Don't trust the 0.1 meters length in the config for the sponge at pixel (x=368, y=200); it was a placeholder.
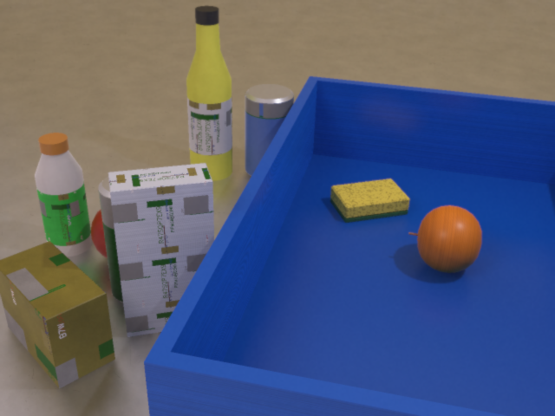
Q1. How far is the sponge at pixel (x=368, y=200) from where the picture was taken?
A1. 0.838 meters

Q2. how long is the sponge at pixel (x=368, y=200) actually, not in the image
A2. 0.095 meters

